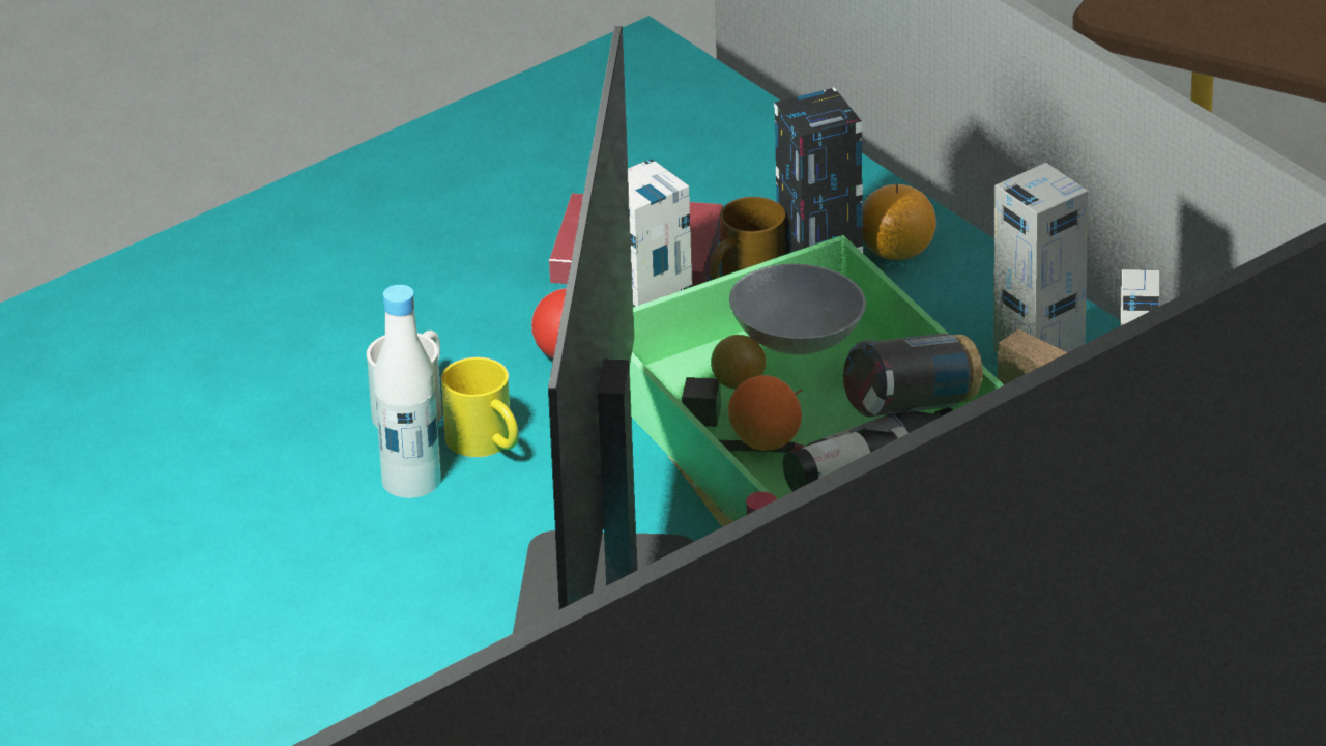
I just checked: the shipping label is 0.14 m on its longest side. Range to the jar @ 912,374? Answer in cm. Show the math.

True size ~ 14.2 cm
Endpoints: (843, 382), (981, 365)
Size in pixels = sqrt((981 - 843)**2 + (382 - 365)**2) = 139 px
Focal length ~ 5420 px
Depth = focal length * true size / size in pixels = 5420 * 14.2 / 139 = 553.7 cm
